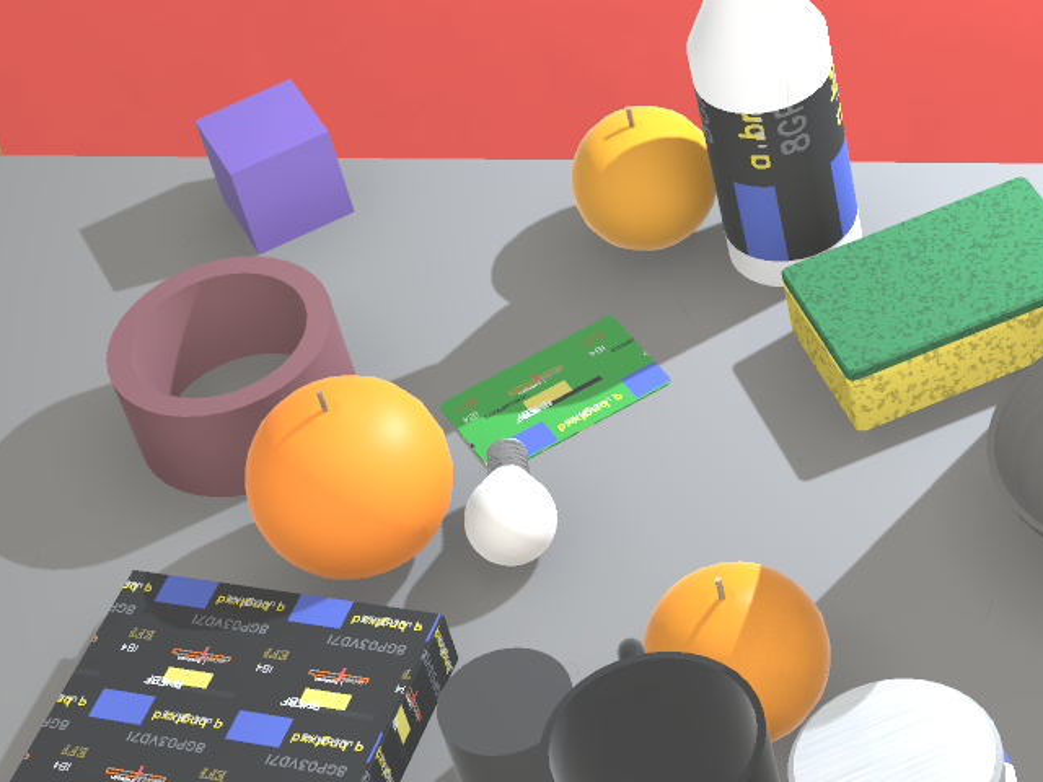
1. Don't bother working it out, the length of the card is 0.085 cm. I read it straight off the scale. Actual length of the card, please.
It looks closer to 0.085 m, so I'd double-check that 0.085 cm.
